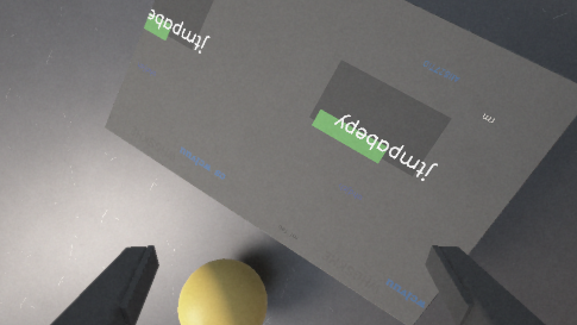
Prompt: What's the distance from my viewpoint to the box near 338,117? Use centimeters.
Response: 17.6 centimetres

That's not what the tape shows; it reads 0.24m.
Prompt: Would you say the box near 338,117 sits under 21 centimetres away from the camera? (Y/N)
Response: N

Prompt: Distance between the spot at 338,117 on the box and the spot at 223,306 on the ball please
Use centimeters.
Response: 19.7 centimetres

